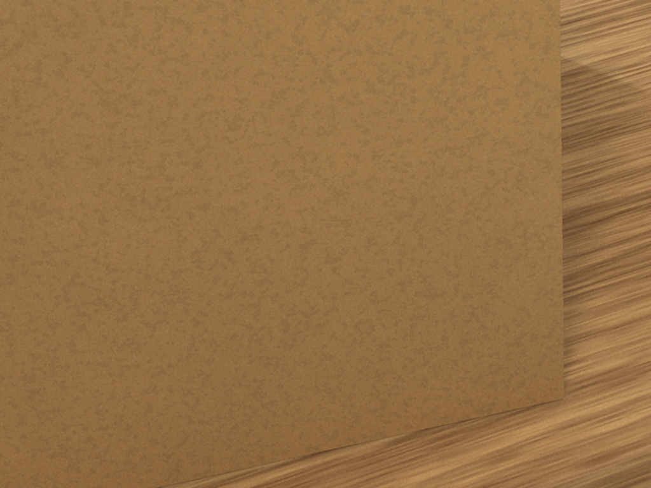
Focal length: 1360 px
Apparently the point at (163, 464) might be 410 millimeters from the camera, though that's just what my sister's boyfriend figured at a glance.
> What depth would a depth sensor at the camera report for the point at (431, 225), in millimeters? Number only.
479
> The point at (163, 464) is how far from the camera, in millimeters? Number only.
515
